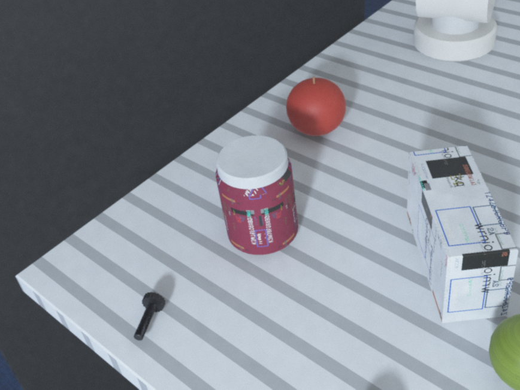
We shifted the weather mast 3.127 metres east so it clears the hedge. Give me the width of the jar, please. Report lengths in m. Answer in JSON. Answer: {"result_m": 0.08}
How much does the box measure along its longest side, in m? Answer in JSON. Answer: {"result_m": 0.178}
